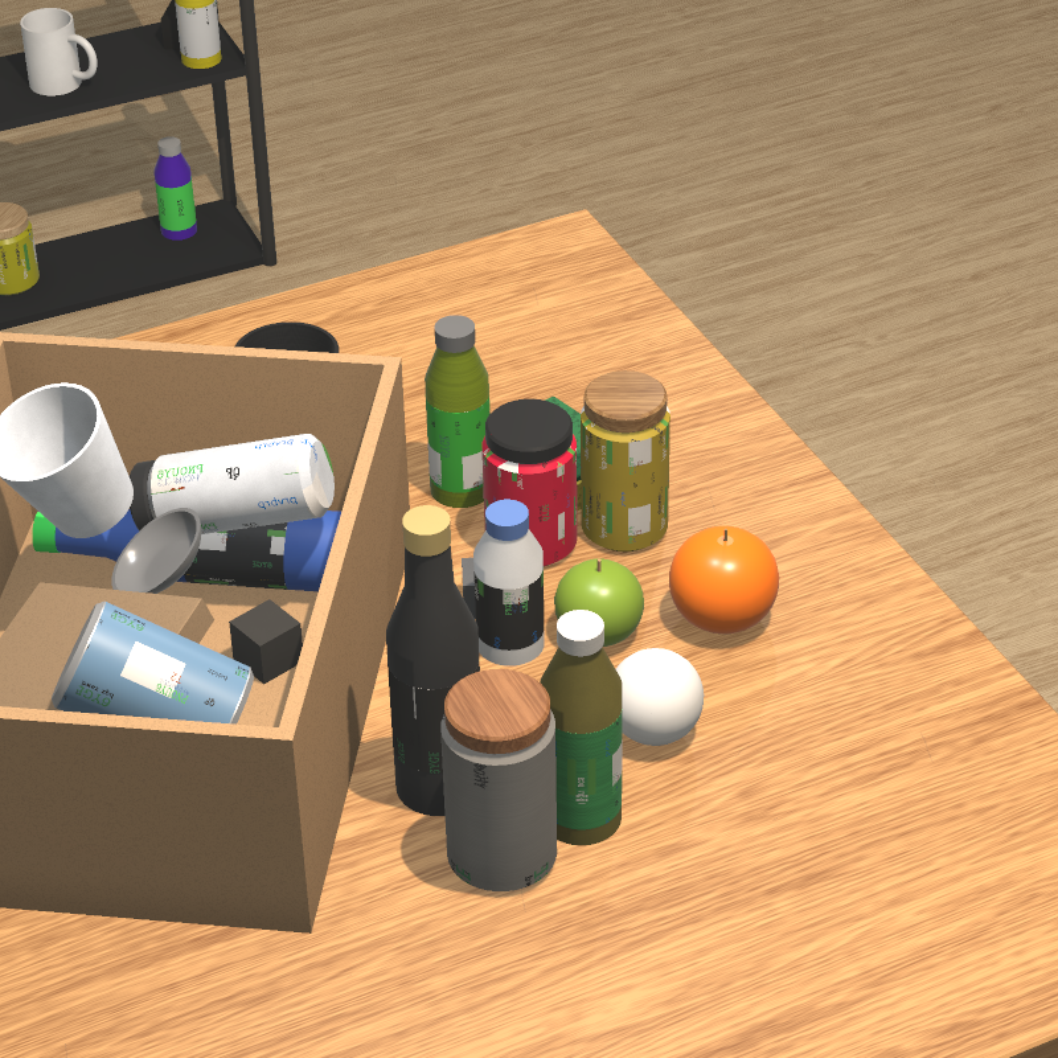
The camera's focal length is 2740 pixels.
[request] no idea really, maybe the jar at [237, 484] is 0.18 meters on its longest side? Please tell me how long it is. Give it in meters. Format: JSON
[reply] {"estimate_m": 0.14}
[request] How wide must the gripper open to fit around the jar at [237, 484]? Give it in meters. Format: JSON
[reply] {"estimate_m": 0.06}
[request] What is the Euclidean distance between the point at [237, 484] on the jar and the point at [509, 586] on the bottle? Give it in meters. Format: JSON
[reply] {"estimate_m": 0.2}
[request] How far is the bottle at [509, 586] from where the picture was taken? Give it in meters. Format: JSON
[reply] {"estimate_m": 1.91}
